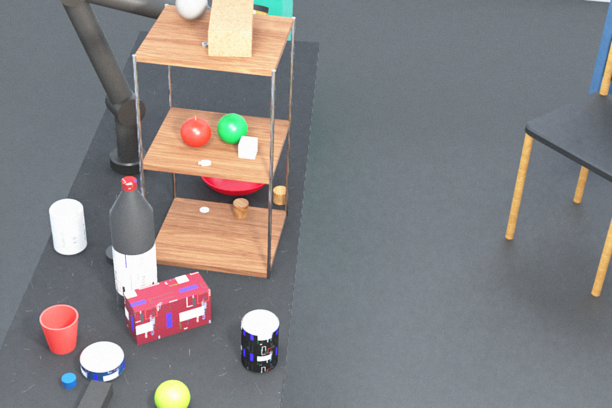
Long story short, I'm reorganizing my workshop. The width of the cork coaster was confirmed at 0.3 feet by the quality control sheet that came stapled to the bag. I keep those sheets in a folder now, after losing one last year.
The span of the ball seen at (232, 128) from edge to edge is 0.2 feet.
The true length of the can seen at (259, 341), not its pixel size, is 0.4 feet.
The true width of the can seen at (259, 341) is 0.2 feet.
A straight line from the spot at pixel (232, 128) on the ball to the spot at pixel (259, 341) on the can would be 1.6 feet long.
